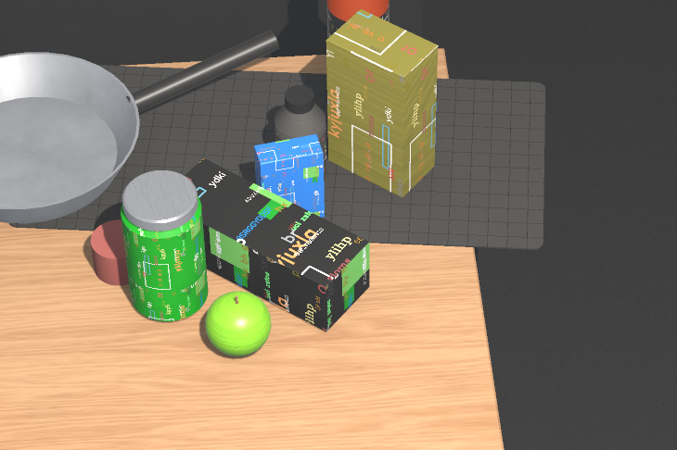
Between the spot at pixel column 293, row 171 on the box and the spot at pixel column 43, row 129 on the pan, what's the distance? about 31 cm
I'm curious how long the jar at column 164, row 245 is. about 16 cm
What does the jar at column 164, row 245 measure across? about 8 cm
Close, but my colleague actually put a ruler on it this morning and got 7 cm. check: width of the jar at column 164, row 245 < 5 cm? no
